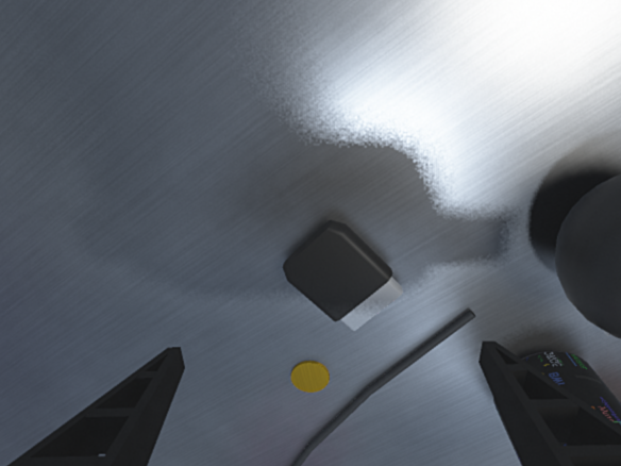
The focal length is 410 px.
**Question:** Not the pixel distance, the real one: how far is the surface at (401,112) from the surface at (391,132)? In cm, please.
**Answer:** 0.9 cm.

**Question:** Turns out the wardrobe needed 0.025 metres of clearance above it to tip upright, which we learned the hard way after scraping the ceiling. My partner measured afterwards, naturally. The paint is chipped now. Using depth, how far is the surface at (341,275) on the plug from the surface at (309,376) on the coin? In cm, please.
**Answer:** 6.9 cm.

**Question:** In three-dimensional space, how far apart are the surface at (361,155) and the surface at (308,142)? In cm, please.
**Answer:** 2.2 cm.

